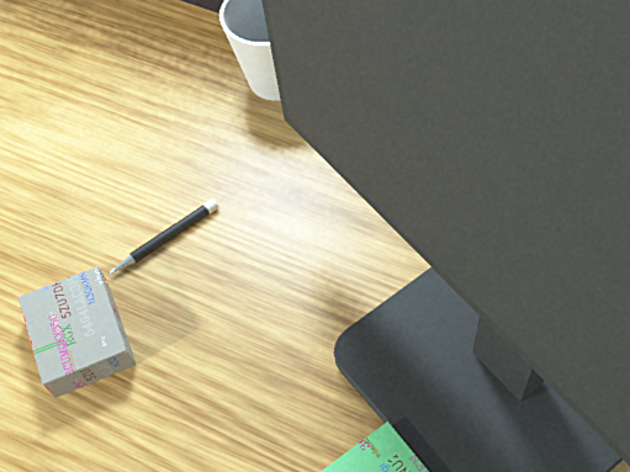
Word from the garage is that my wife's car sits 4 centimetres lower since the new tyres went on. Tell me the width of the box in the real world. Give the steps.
Distance ≈ 63.8 cm
Edge pixels: (32, 347), (119, 317)
Span in the image = √((119 − 32)² + (347 − 317)²) = 92 px
Focal length ≈ 800 px
True span = distance × span in the image ÷ focal length = 63.8 × 92 ÷ 800 = 7.3 cm
